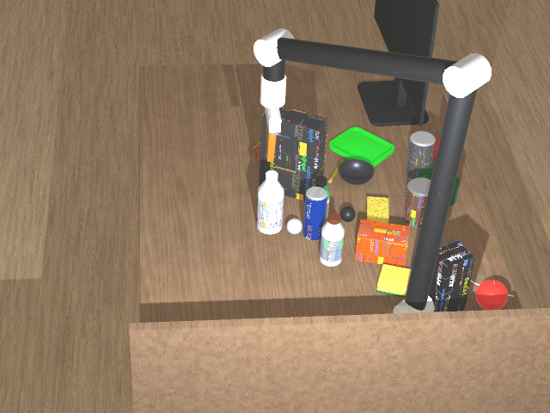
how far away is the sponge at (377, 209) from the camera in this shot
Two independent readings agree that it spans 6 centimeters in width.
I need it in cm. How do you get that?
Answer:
True size: about 6.0 cm (as stated)
Endpoints: (366, 209), (388, 209)
Size in the image = 388 - 366 = 22 px
Focal length: about 1190 px
Depth = focal length * true size / size in the image = 1190 * 6.0 / 22 = 324.5 cm
